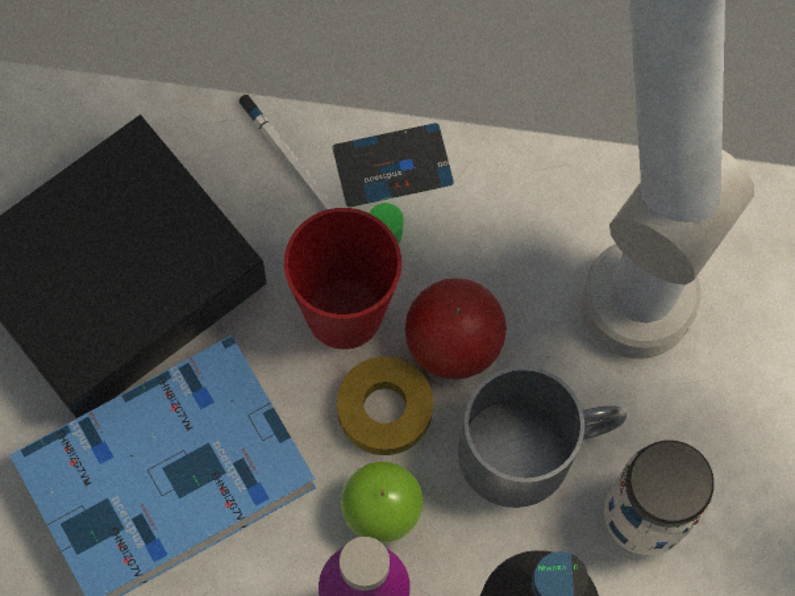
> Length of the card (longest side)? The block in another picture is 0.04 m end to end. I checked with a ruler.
My estimate is 0.08 m.
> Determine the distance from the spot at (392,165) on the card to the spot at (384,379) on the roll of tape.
approx 0.18 m
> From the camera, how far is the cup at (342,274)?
Around 1.29 m.
